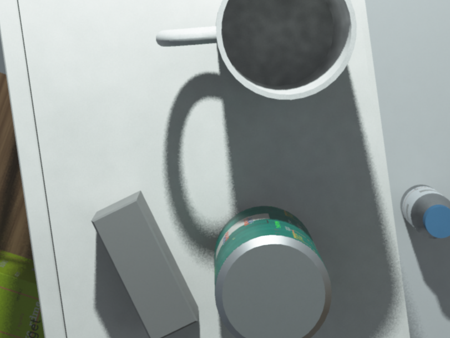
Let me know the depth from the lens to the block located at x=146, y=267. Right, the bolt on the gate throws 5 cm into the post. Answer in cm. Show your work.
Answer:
Physical span ≈ 9.0 cm
Opposite edges: (114, 202), (177, 330)
Span in the image = sqrt((177 - 114)^2 + (330 - 202)^2) = 143 px
Focal length ≈ 1230 px
Distance = focal length * physical span / span in the image = 1230 * 9.0 / 143 = 77.4 cm
